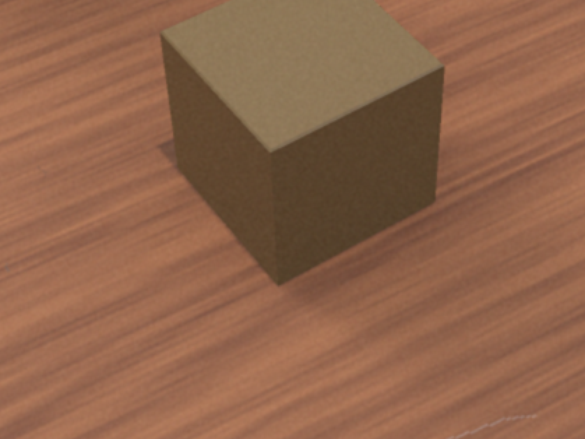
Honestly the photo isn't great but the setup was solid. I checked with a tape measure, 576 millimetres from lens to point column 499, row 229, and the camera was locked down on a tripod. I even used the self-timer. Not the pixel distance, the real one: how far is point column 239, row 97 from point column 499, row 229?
126 millimetres

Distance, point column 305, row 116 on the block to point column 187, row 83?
56 millimetres

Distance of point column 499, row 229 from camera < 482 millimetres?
no

